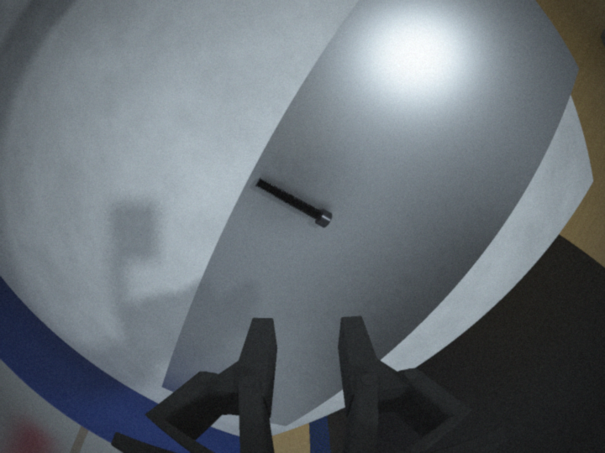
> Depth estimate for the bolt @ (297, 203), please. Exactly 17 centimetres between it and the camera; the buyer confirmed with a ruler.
17 centimetres.
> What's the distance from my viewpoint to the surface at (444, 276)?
Approx. 21.1 centimetres.
